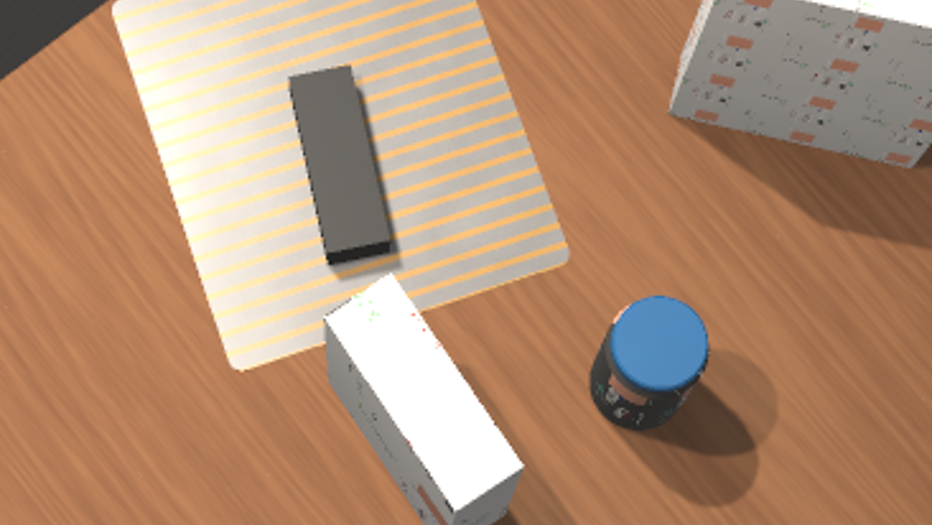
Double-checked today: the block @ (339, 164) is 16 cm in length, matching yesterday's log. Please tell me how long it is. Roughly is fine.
16 cm
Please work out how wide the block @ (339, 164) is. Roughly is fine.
~5 cm
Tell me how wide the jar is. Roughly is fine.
~8 cm
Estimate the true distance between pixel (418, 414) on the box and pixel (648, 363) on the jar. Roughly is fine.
~19 cm
